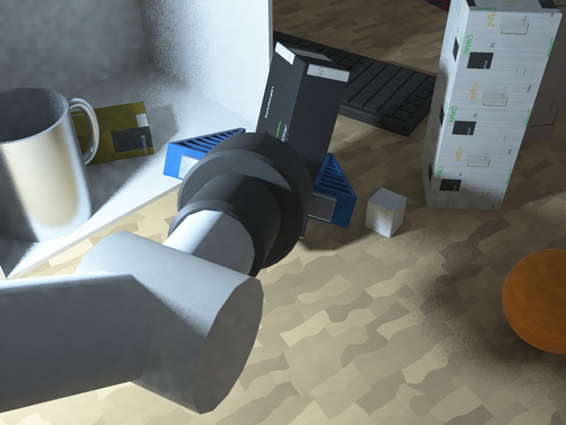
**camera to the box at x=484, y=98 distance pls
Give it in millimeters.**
515mm or so.

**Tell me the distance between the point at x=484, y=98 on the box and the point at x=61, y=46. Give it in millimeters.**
approx 495mm

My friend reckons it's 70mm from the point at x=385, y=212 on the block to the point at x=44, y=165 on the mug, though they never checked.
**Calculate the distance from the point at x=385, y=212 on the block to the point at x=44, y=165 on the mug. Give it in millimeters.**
Roughly 304mm.

